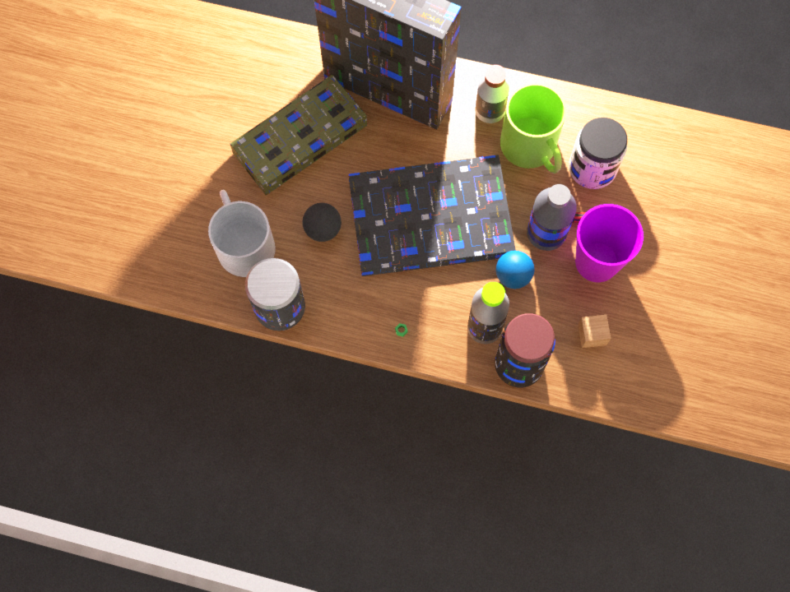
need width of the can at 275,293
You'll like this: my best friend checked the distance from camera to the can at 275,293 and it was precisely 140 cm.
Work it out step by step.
Depth = 140.0 cm (as stated)
Edges: (250, 301), (300, 287)
Span in pixels = √((300 - 250)² + (301 - 287)²) = 52 px
Focal length ≈ 1150 px
Actual span = depth × span in pixels / focal length = 140.0 × 52 / 1150 = 6.3 cm
